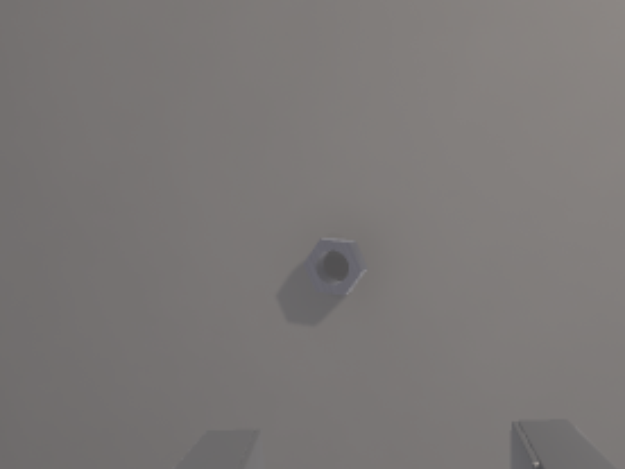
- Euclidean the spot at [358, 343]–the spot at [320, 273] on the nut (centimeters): 4.2
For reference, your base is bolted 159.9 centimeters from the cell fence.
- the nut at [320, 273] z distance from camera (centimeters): 31.9
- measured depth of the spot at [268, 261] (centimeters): 33.6
